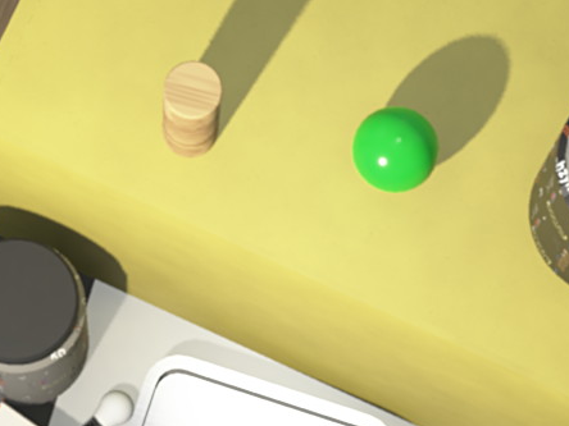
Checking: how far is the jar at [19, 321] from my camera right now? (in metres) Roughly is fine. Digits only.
1.8

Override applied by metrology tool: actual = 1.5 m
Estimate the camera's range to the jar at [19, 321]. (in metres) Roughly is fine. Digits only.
1.5

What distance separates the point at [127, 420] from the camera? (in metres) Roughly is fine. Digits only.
1.6

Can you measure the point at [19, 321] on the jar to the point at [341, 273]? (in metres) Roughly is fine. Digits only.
0.2

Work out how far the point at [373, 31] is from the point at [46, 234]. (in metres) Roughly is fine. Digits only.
0.2

